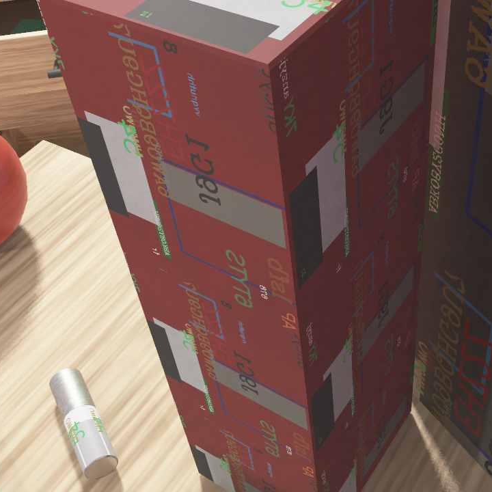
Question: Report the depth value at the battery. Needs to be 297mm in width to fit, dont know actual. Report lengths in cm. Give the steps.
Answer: Real size ≈ 1.4 cm
Edge pixels: (66, 429), (99, 416)
Size in the image = √((99 - 66)² + (429 - 416)²) = 35 px
Focal length ≈ 760 px
Distance = focal length · real size / size in the image = 760 · 1.4 / 35 = 30.4 cm
